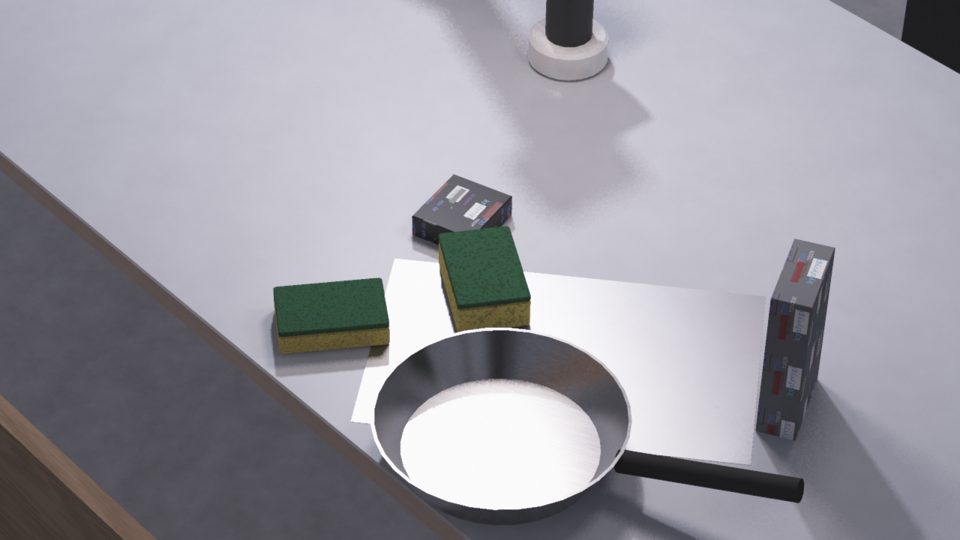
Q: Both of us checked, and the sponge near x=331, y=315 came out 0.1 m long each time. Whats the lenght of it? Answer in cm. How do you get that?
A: Real size ≈ 10.0 cm (as stated)
So the length is 10.0 cm.
